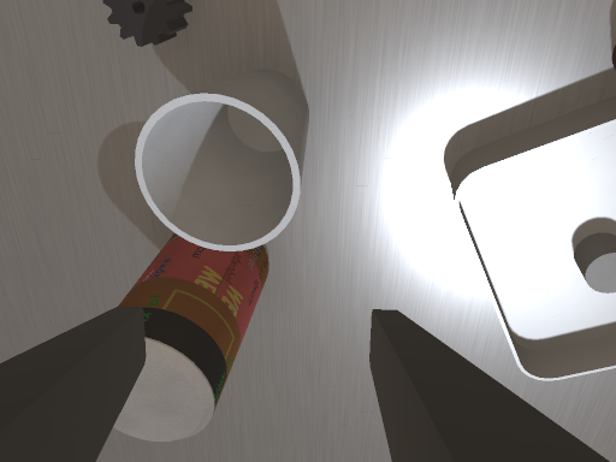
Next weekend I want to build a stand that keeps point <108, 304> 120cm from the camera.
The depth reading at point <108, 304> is 37.4cm.
